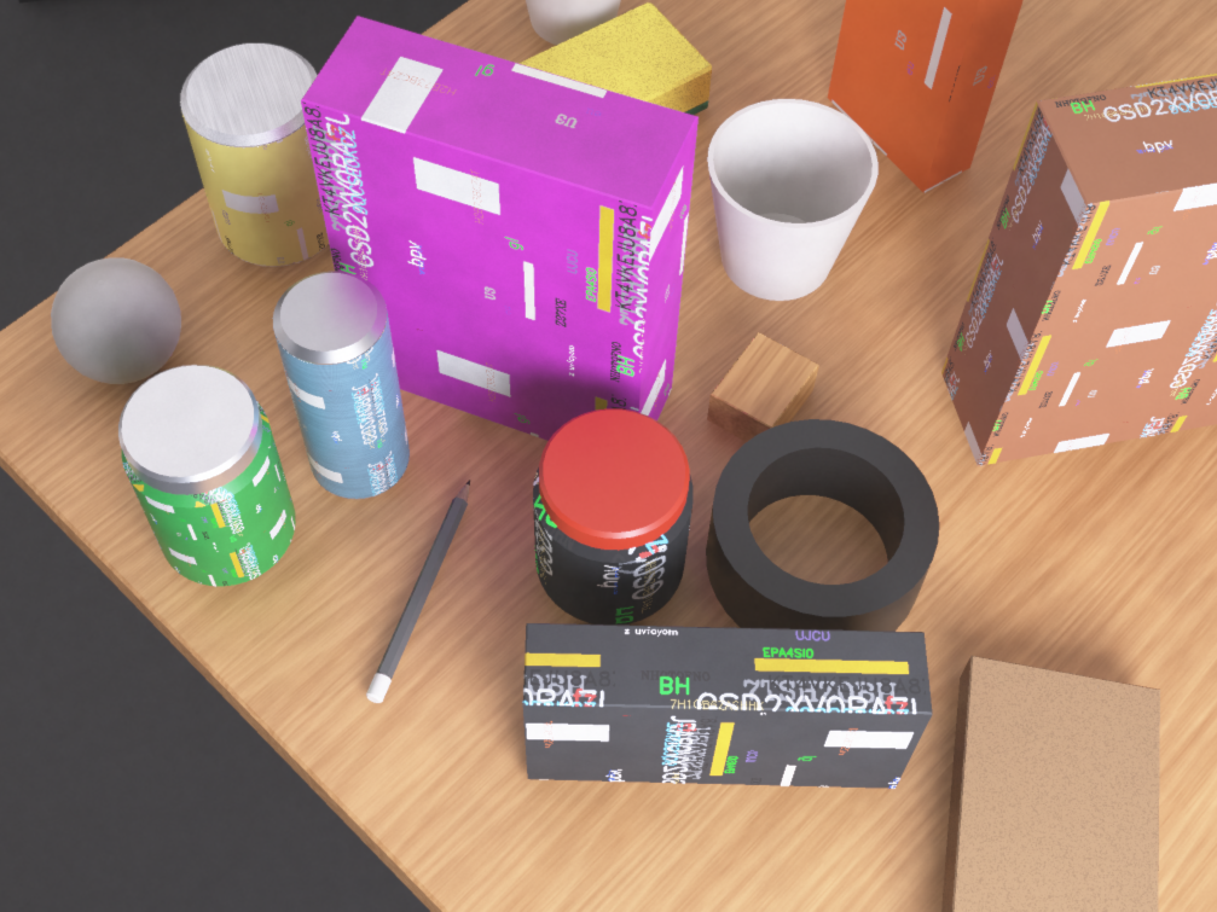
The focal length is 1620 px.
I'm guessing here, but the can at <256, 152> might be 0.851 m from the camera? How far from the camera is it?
0.844 m
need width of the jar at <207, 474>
0.067 m
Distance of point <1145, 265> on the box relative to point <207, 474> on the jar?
0.431 m
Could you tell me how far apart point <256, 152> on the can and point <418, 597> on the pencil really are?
0.247 m
